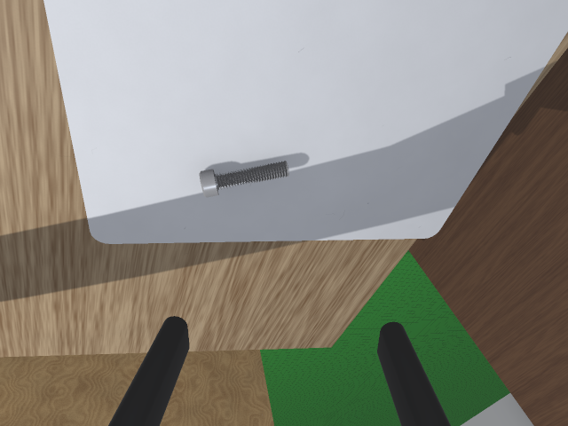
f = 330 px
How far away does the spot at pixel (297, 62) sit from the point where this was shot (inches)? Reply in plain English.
Roughly 7.9 in.
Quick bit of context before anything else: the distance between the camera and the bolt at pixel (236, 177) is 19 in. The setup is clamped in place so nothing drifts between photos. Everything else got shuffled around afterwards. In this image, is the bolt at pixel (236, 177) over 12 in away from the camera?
Yes
